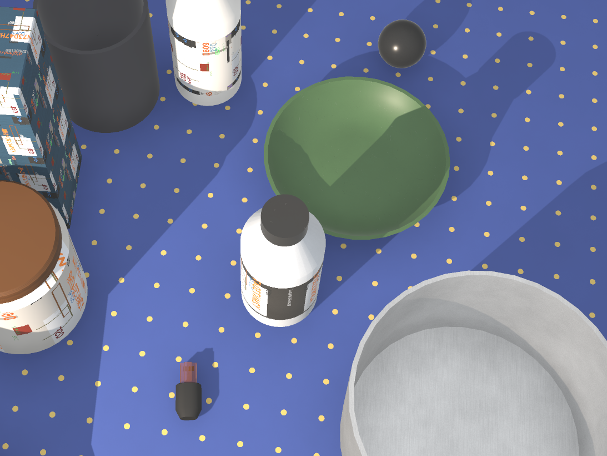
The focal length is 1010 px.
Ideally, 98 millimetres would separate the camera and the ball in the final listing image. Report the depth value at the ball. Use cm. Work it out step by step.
Physical size ~ 3.7 cm
Edges: (380, 54), (423, 33)
Size in the image = sqrt((423 - 380)**2 + (54 - 33)**2) = 48 px
Distance = focal length * physical size / size in the image = 1010 * 3.7 / 48 = 77.9 cm
